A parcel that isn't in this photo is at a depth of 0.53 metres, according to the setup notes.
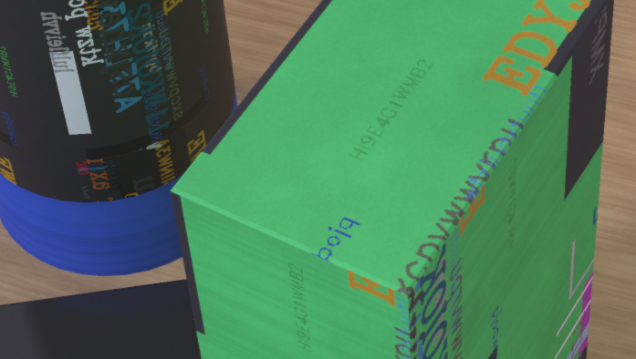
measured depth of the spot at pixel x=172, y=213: 0.665 metres
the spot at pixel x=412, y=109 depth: 0.474 metres
